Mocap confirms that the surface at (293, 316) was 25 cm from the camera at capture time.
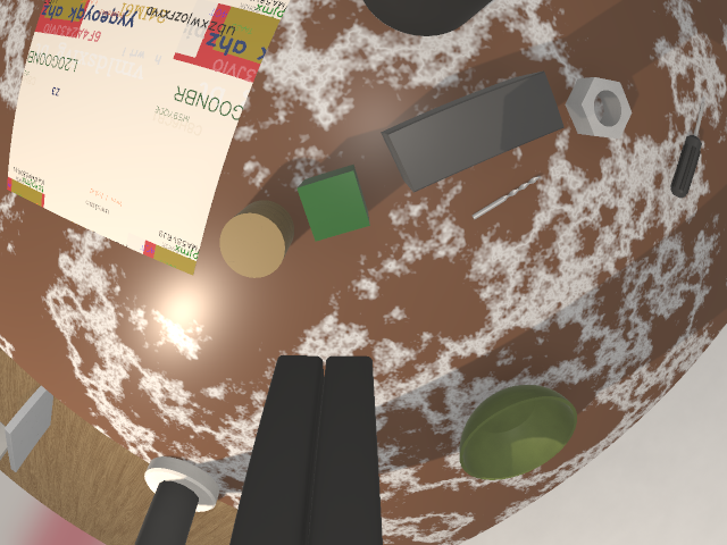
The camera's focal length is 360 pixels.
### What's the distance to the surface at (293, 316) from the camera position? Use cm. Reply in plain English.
That's given as 25 cm.

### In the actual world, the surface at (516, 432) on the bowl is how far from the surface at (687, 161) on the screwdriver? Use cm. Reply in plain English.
It comes to 28 cm.

